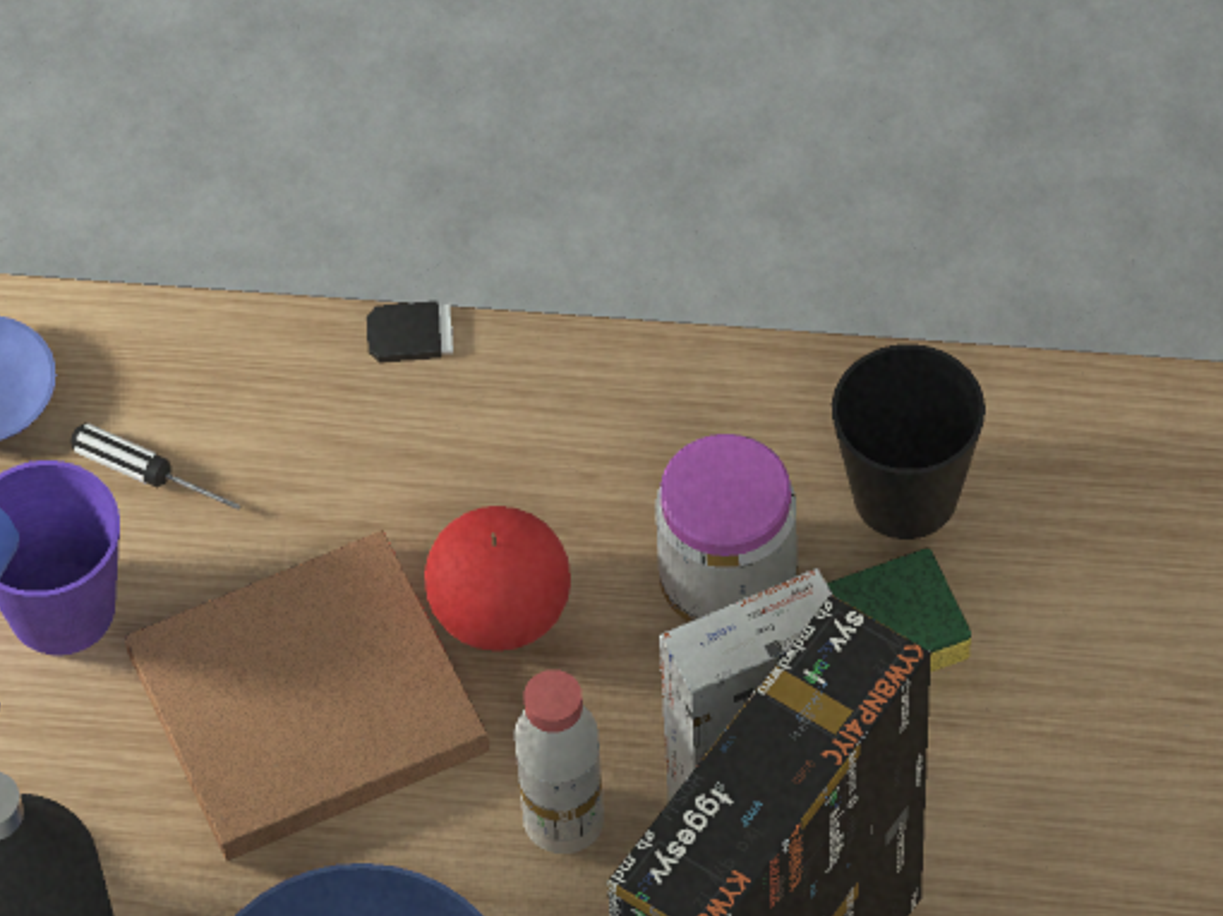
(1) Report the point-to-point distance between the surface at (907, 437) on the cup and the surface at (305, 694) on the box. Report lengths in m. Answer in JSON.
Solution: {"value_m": 0.4}
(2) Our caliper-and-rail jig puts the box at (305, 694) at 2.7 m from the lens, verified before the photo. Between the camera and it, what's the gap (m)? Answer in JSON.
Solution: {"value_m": 2.7}
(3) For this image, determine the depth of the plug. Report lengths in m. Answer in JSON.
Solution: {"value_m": 2.8}
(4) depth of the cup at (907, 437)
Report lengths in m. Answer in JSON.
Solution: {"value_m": 2.8}
